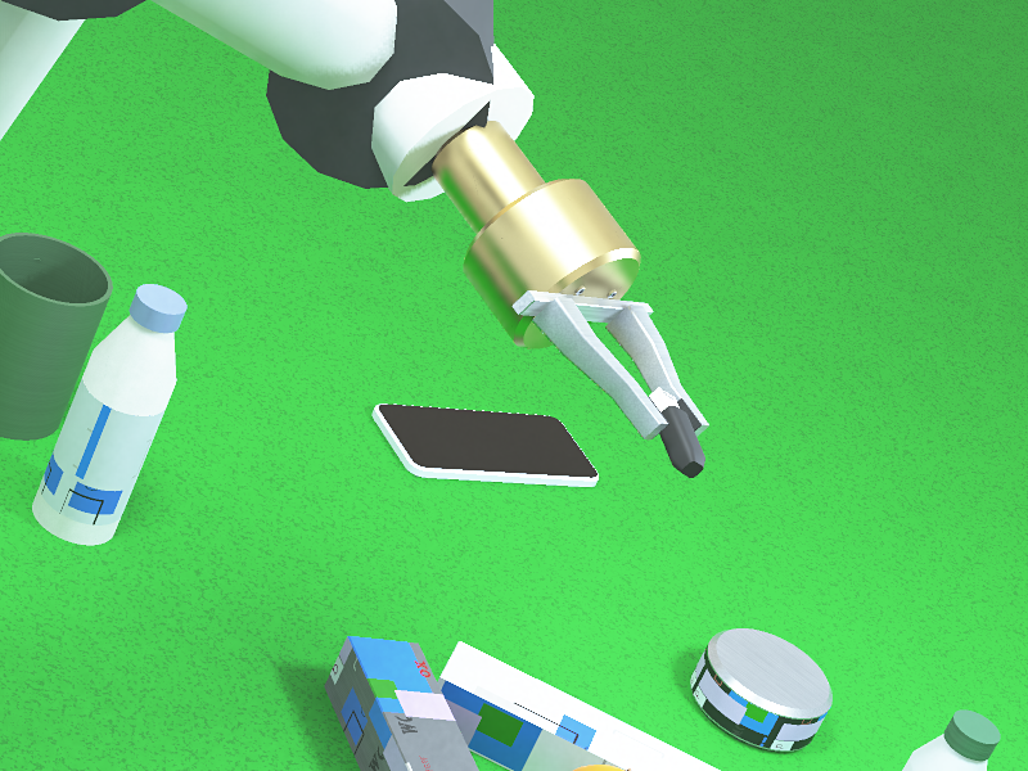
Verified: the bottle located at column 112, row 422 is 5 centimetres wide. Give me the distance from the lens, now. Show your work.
Actual size ≈ 5.0 cm (your figure)
Opposite edges: (75, 397), (156, 430)
Size in pixels = sqrt((156 - 75)^2 + (430 - 397)^2) = 87 px
Focal length ≈ 3280 px
Distance = focal length * actual size / size in pixels = 3280 * 5.0 / 87 = 188.5 cm
